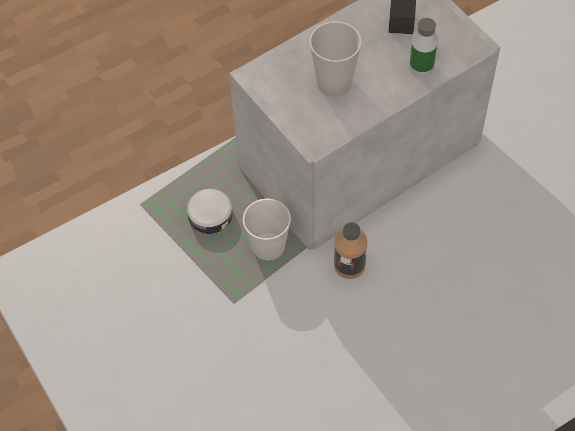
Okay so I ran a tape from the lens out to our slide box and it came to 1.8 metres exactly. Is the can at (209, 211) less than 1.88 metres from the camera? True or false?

false

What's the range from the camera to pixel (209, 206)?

approx. 2.25 metres

